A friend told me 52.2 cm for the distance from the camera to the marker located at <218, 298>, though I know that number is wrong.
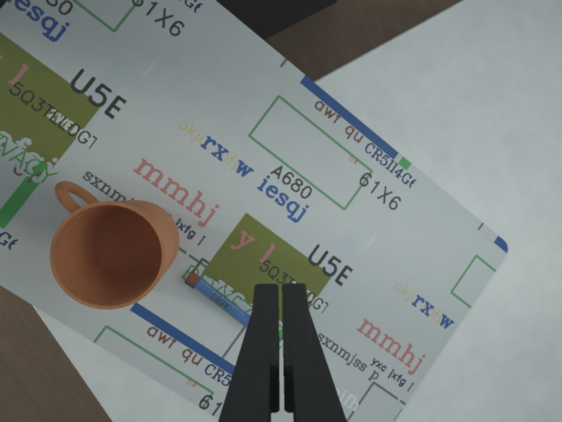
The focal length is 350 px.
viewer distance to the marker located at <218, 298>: 39.8 cm
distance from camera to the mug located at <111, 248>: 38.6 cm
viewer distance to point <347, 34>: 127.7 cm
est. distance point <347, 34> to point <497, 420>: 121.6 cm
